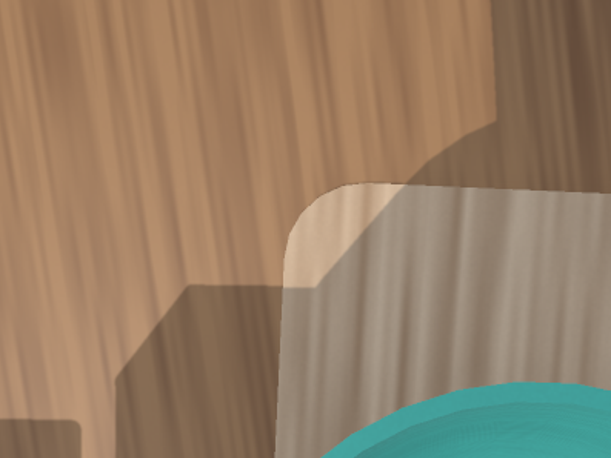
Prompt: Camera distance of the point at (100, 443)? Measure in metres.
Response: 0.154 m

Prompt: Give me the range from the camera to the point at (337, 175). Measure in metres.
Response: 0.153 m

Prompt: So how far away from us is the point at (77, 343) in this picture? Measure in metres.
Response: 0.153 m

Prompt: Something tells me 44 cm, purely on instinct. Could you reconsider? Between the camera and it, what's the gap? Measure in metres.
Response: 0.153 m

